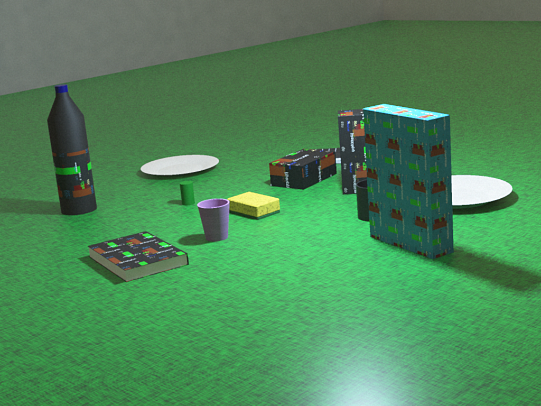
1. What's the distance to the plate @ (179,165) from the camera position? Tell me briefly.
The plate @ (179,165) is at a depth of 261 centimeters.
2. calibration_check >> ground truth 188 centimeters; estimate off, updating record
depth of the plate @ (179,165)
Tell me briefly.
Relative to the camera, the plate @ (179,165) sits at a depth of 188 centimeters.
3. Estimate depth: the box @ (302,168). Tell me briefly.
The box @ (302,168) is at a depth of 163 centimeters.
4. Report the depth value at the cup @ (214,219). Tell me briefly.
In camera coordinates, the cup @ (214,219) has a depth of 138 centimeters.
